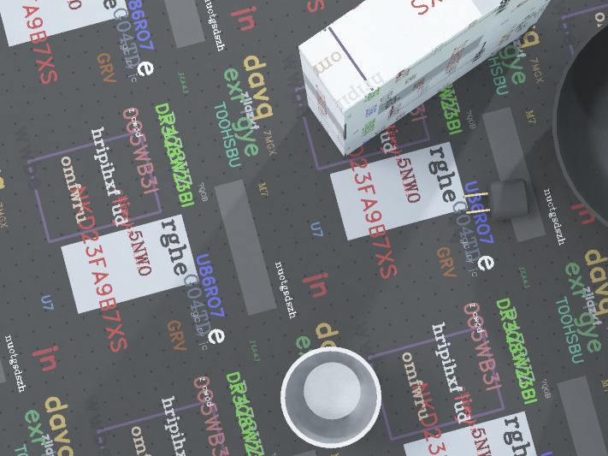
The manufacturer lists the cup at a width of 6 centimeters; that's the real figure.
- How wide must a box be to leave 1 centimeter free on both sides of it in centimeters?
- That would be 8 centimeters.
